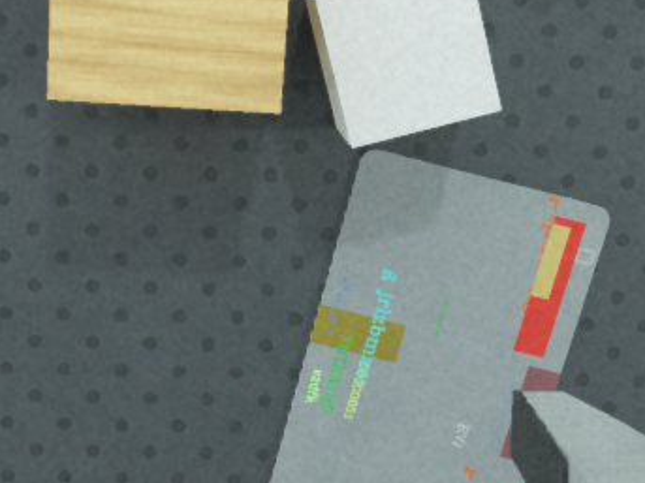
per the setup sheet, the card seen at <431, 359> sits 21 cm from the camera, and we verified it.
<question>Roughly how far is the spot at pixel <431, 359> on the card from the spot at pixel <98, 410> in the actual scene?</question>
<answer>7.4 cm</answer>
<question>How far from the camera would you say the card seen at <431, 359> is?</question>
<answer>21 cm</answer>
